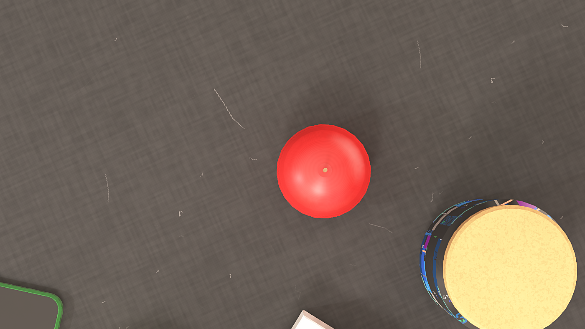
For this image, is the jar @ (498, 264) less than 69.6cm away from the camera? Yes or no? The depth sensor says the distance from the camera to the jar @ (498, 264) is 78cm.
no
